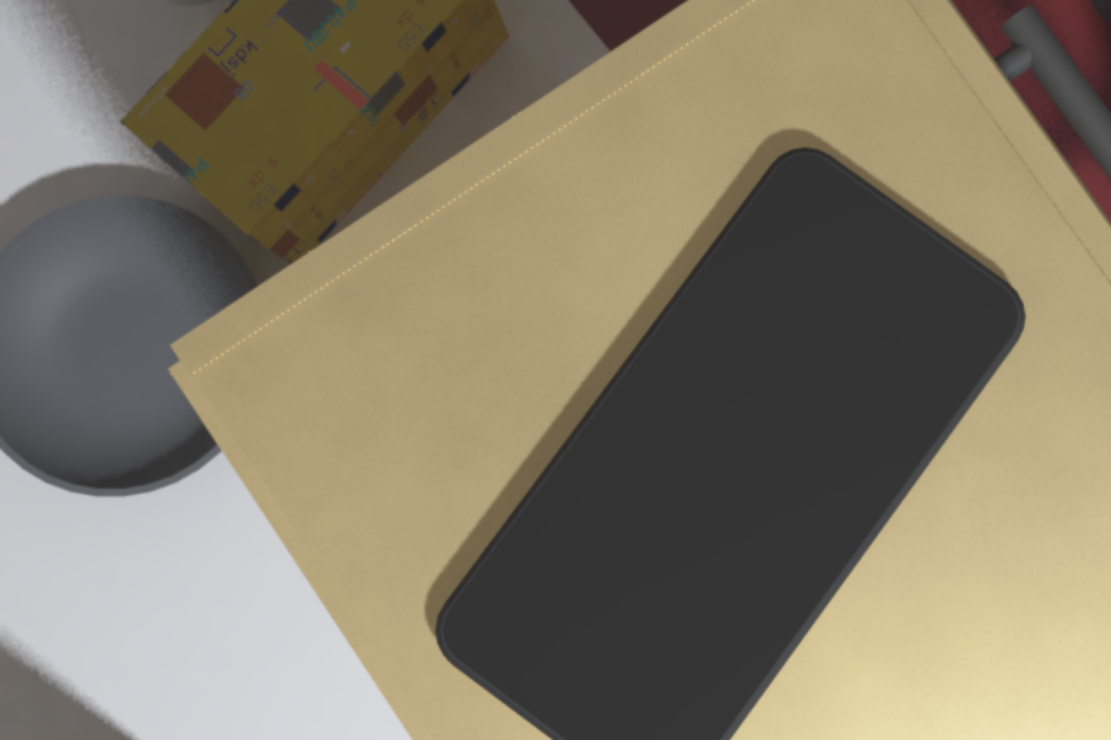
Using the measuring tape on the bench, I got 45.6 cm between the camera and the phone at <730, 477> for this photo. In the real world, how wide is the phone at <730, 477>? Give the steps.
Depth ≈ 45.6 cm (given)
Opposite edges: (607, 386), (855, 566)
Span in pixels = sqrt((855 - 607)^2 + (566 - 386)^2) = 306 px
Focal length ≈ 1830 px
Real span = depth * span in pixels / focal length = 45.6 * 306 / 1830 = 7.6 cm
